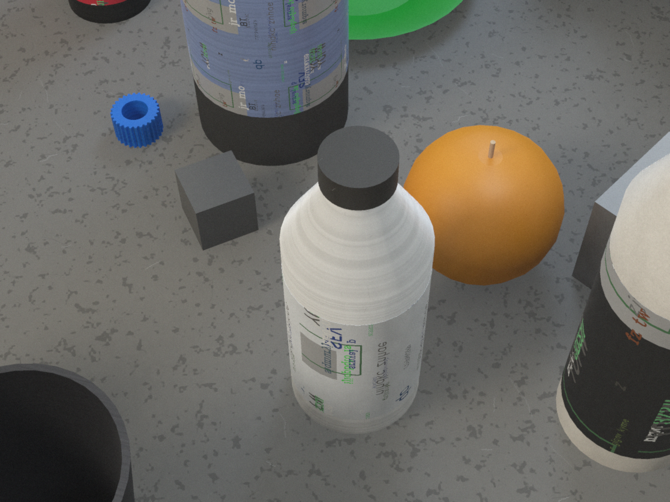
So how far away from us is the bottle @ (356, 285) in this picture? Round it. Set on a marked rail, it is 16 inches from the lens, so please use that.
The bottle @ (356, 285) is at a depth of 16 inches.
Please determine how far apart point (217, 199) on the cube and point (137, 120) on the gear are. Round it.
Going straight from point (217, 199) on the cube to point (137, 120) on the gear covers 4 inches.
